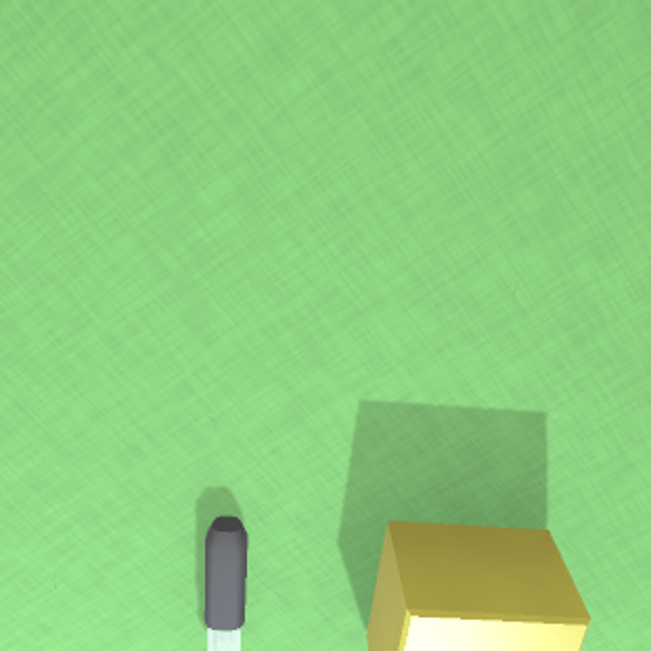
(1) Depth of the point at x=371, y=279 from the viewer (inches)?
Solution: 9.6 inches or so.
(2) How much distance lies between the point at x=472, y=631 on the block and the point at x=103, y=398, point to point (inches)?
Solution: Straight line: 5.2 inches.
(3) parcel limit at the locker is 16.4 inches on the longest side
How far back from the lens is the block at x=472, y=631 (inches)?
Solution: It's about 9.9 inches away.
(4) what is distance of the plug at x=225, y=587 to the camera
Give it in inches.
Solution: The camera is 10.9 inches from the plug at x=225, y=587.
